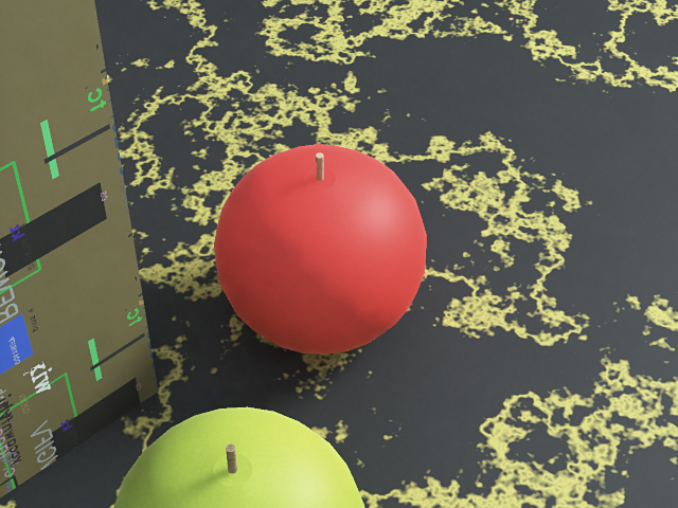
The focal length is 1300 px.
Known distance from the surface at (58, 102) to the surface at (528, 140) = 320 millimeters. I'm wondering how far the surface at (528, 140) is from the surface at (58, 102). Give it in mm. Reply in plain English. Straight line: 320 millimeters.
